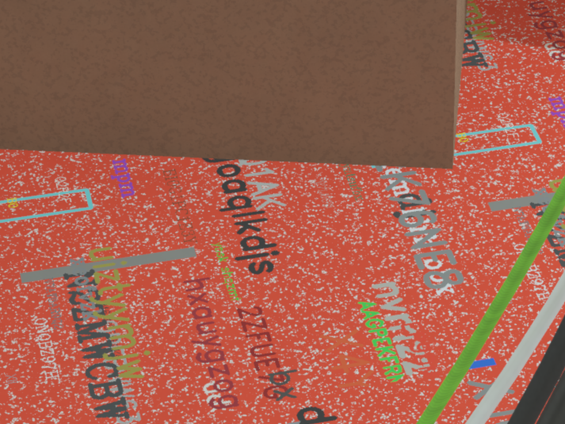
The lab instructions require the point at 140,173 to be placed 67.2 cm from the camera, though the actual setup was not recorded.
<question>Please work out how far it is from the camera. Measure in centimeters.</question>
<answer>92.7cm.</answer>
